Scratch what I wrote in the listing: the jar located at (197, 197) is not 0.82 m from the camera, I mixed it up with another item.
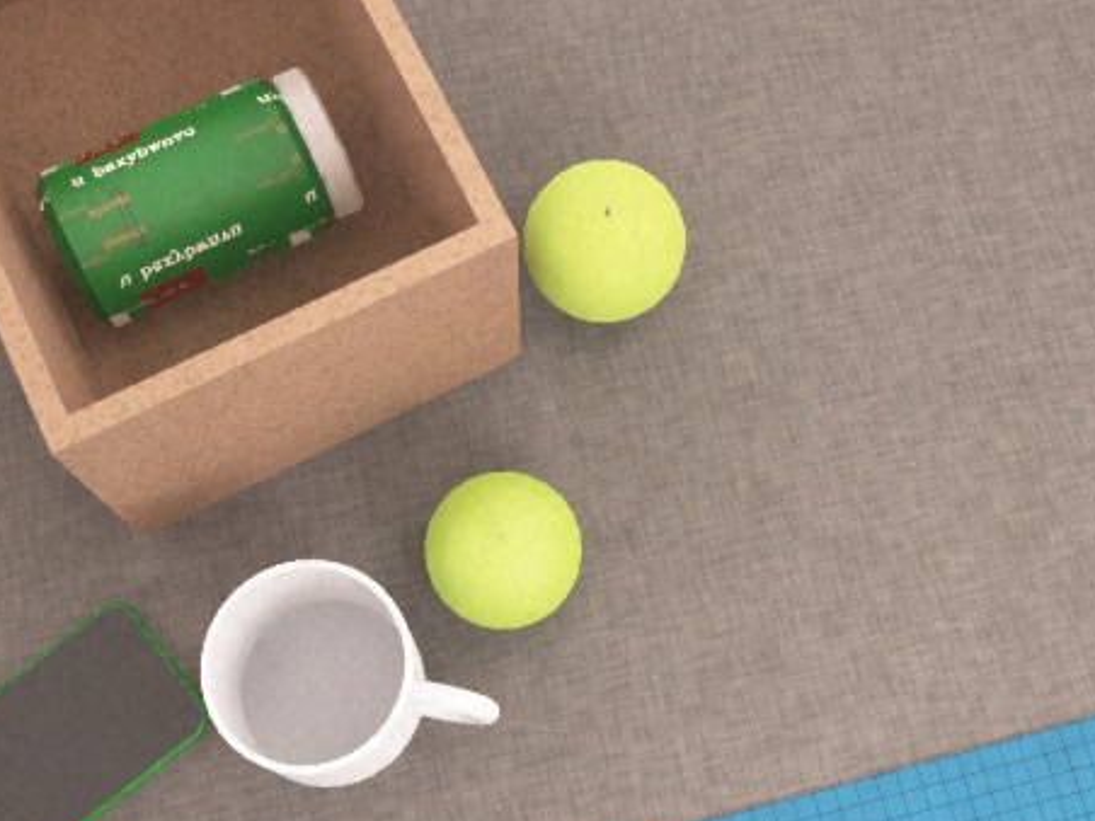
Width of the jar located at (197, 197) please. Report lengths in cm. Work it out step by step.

Distance from the camera ≈ 84.1 cm
Opposite edges: (164, 119), (234, 273)
Span in pixels = √((234 - 164)² + (273 - 119)²) = 169 px
Focal length ≈ 1800 px
Physical span = distance from the camera × span in pixels / focal length = 84.1 × 169 / 1800 = 7.9 cm
